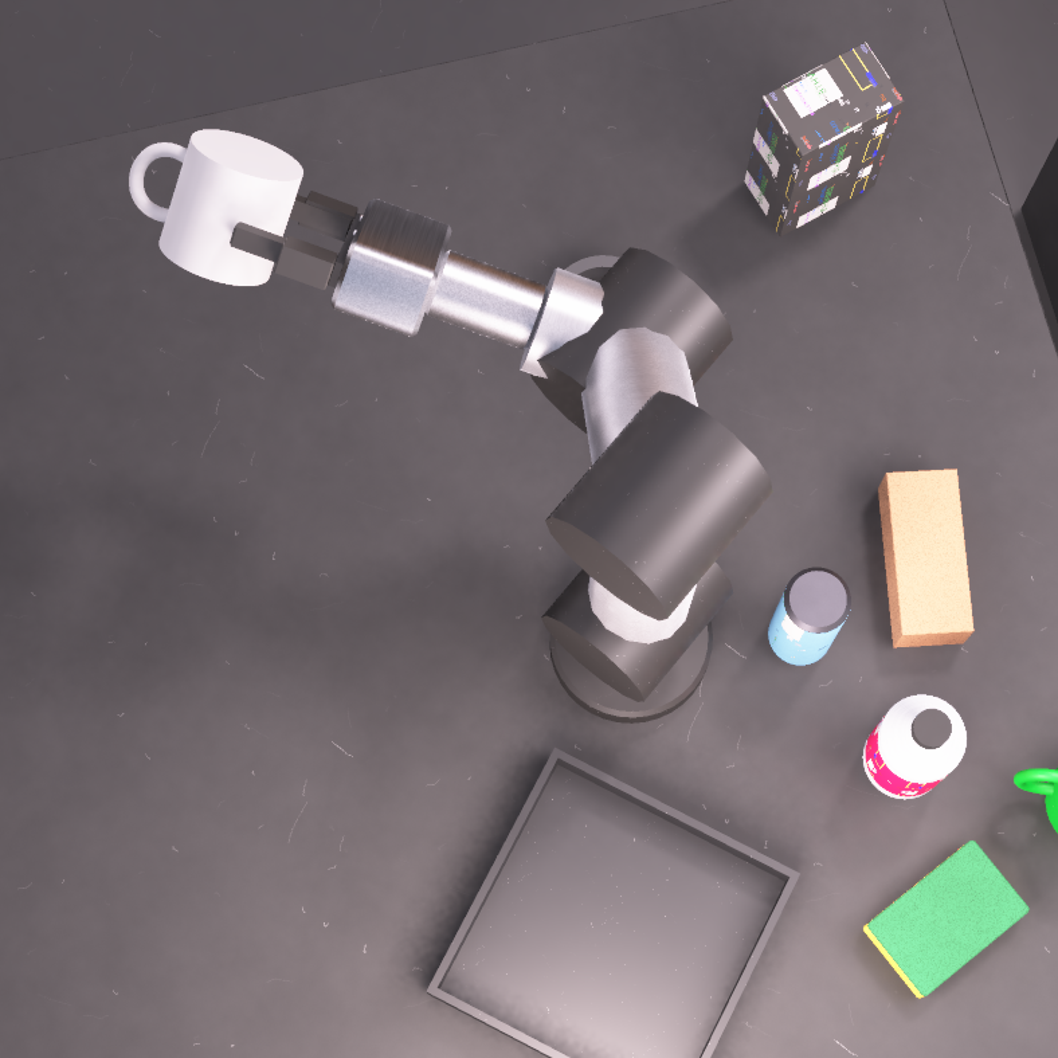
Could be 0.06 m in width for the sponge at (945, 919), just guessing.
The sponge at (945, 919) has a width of 0.07 m.
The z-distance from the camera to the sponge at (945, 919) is 1.89 m.
